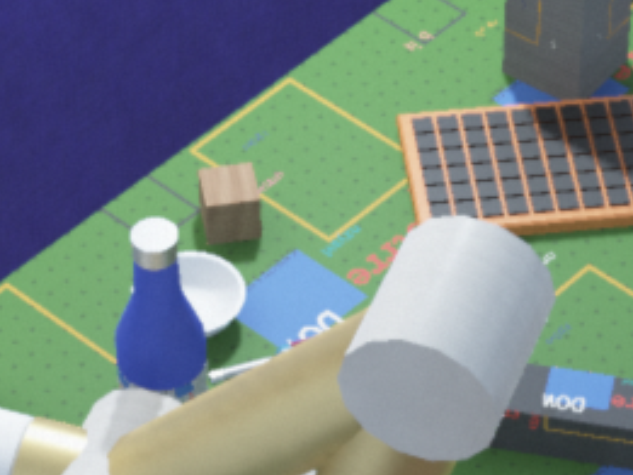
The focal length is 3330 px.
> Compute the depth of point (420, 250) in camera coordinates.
Looks like 6.2 ft.
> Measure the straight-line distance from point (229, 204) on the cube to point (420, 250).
Roughly 1.8 ft in a straight line.
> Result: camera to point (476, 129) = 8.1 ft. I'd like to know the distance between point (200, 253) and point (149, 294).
I get 0.8 ft.
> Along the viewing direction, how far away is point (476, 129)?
The depth is 8.1 ft.
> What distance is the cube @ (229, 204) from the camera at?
7.8 ft from the camera.
